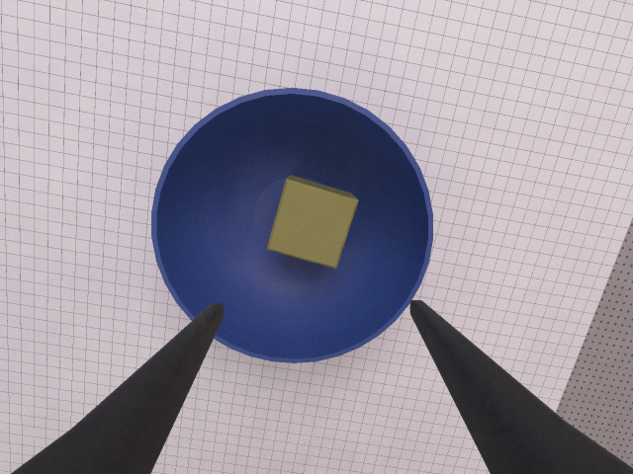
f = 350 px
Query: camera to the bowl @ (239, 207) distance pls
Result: 25.1 cm, roughly.
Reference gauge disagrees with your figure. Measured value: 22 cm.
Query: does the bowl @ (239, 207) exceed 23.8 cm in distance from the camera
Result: no
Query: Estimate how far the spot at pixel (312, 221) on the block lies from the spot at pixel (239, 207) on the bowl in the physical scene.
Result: 6 cm
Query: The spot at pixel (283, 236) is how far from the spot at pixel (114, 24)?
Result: Straight line: 15.8 cm.
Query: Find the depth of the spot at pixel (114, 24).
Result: That's 20 cm.
